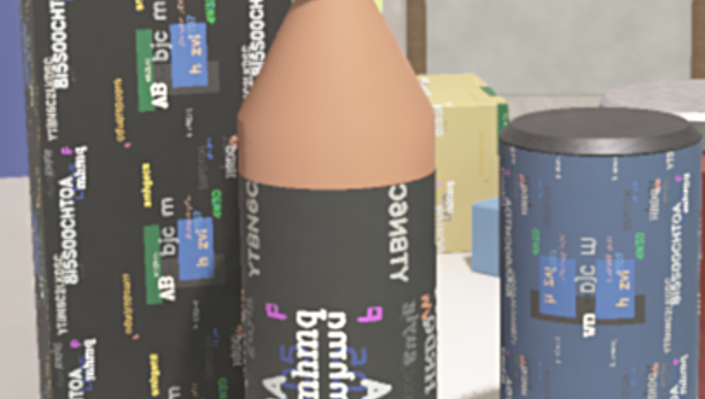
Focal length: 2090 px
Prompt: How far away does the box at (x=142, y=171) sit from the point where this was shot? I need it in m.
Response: 0.728

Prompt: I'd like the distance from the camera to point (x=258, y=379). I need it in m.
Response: 0.678

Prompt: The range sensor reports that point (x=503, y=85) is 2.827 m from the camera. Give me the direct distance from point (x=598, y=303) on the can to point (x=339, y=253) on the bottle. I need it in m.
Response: 0.084

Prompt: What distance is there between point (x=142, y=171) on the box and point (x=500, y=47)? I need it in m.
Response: 2.115

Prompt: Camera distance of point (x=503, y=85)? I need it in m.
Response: 2.827

